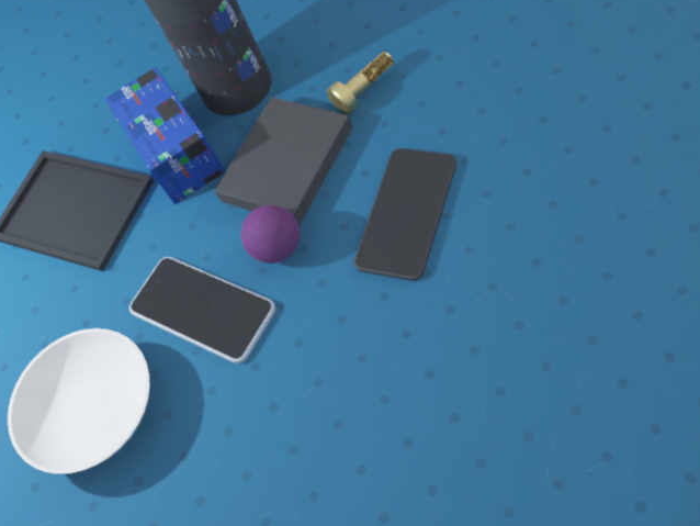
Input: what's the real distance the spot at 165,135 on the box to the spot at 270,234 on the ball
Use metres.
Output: The distance is about 0.182 m.
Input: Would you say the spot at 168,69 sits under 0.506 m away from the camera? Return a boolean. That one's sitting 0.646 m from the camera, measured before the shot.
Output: False
